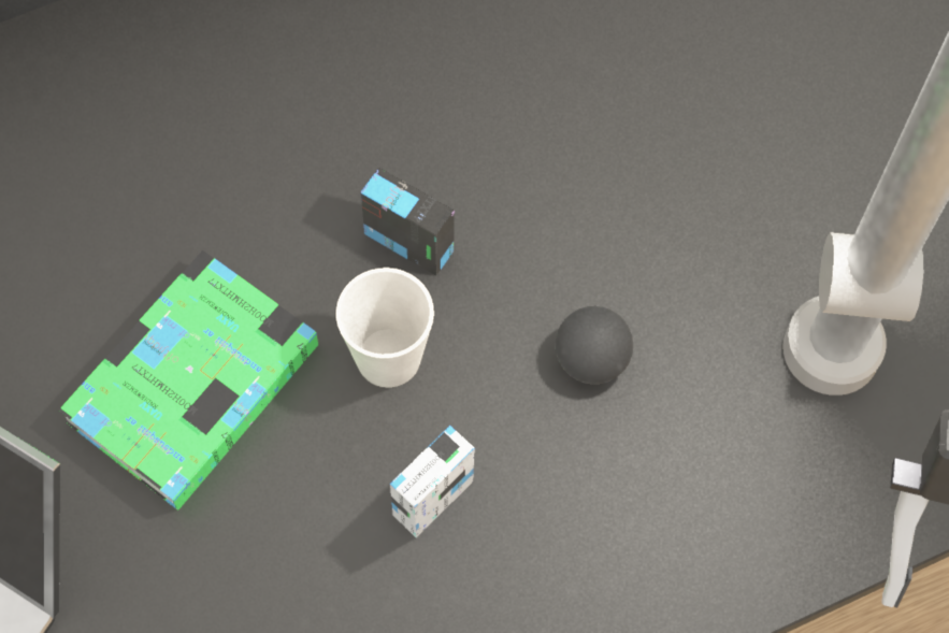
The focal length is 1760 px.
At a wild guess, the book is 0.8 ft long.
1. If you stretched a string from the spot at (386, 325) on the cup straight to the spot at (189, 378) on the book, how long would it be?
Approx. 0.6 ft.
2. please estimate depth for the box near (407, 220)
Approx. 4.9 ft.
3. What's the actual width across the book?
Approx. 0.4 ft.
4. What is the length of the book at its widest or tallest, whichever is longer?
Approx. 0.6 ft.
